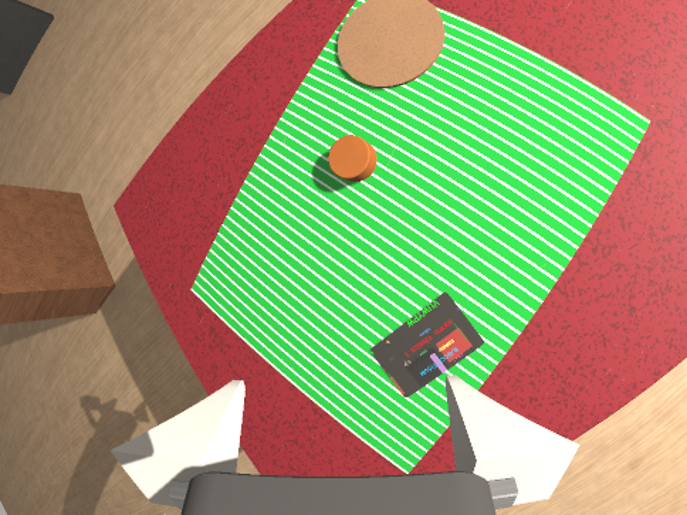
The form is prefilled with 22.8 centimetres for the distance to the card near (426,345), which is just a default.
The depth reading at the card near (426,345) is 34.5 centimetres.
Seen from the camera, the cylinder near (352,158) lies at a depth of 34.9 centimetres.
